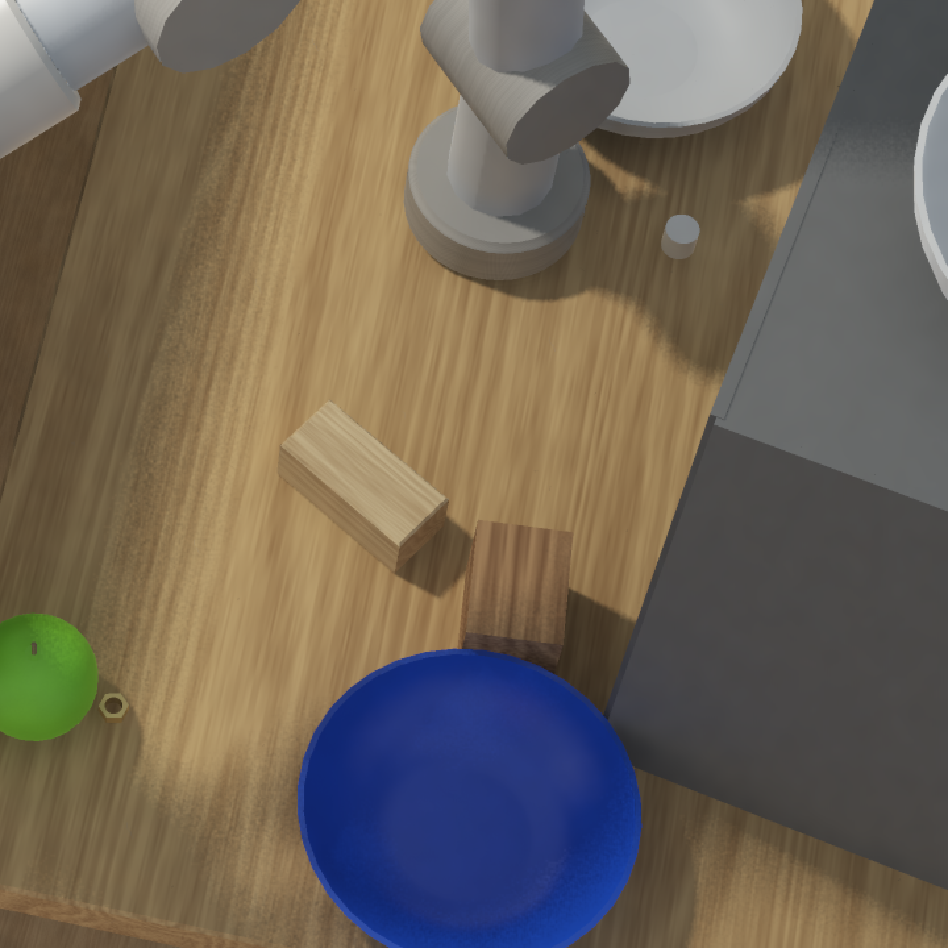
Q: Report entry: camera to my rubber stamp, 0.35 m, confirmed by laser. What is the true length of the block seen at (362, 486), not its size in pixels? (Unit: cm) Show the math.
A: Distance from the camera ≈ 169.0 cm
Endpoints: (296, 429), (427, 541)
Apparent size = √((427 - 296)² + (541 - 429)²) = 172 px
Focal length ≈ 3400 px
True size = distance from the camera × apparent size / focal length = 169.0 × 172 / 3400 = 8.5 cm
